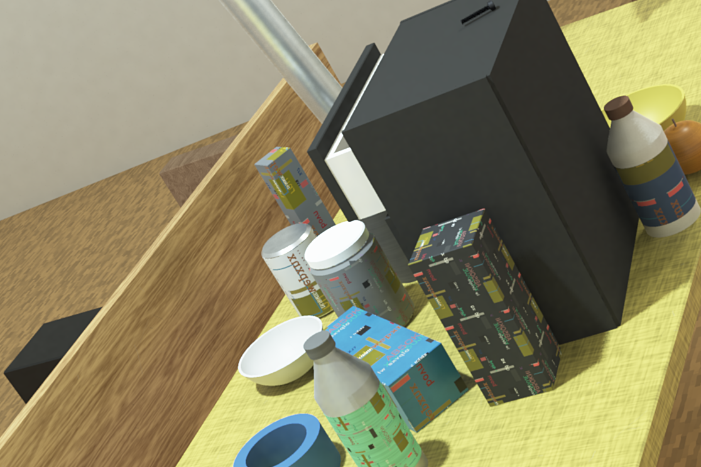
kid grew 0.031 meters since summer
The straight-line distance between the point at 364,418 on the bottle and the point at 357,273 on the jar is 0.32 meters.
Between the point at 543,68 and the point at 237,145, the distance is 0.84 meters.
